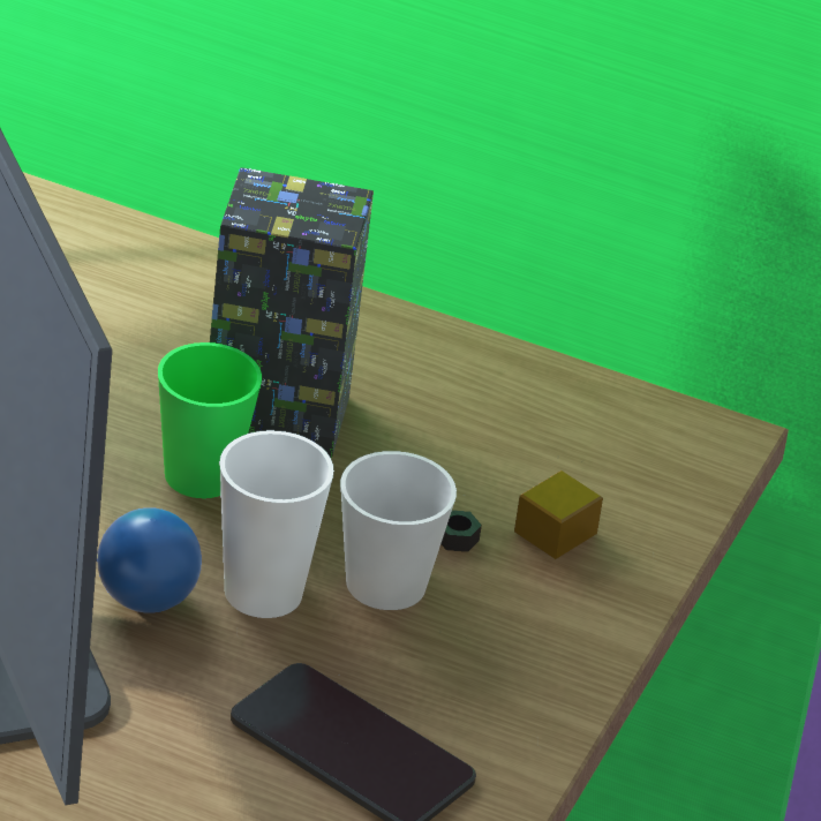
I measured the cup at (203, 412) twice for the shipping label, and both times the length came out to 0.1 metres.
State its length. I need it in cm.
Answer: 10 cm.
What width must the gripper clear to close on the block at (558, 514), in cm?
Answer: 5 cm.
